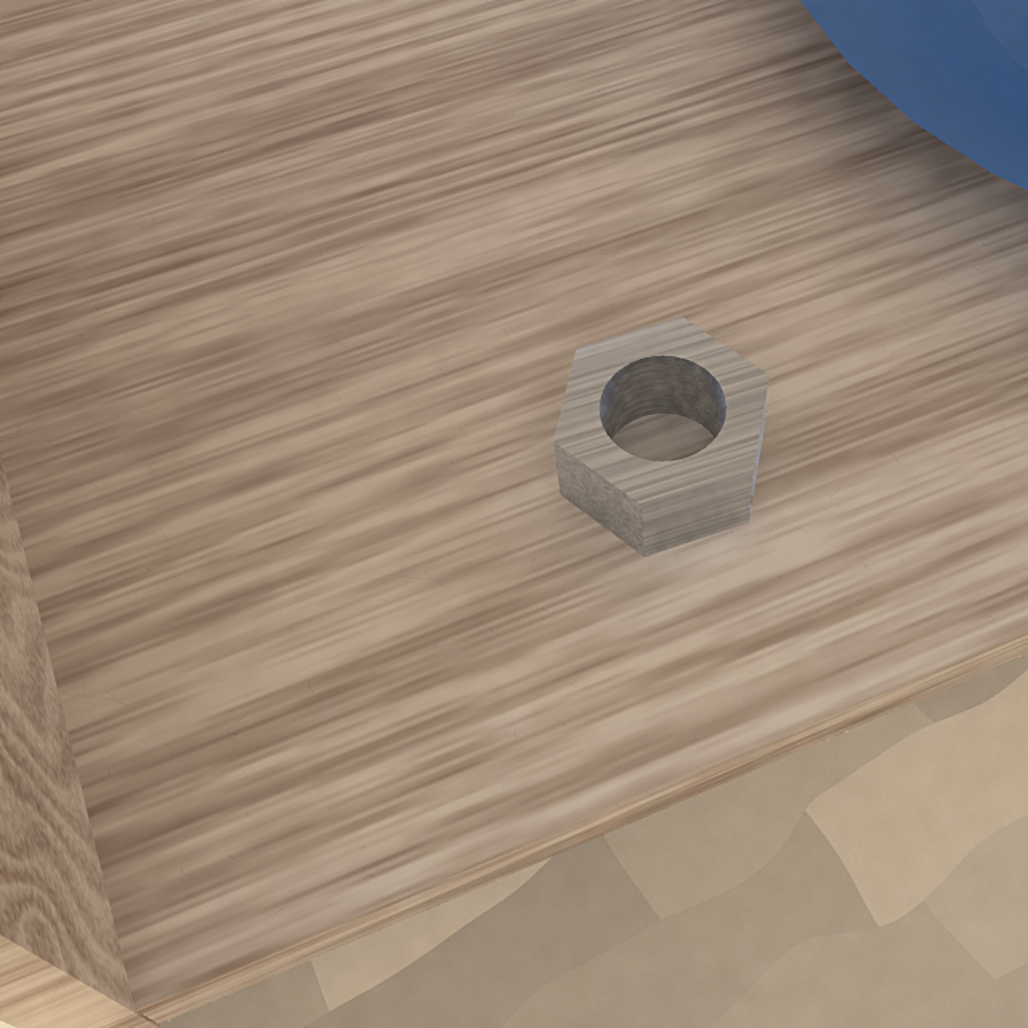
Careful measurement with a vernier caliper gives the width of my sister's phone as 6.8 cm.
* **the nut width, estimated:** 3.3 cm
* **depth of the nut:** 24 cm
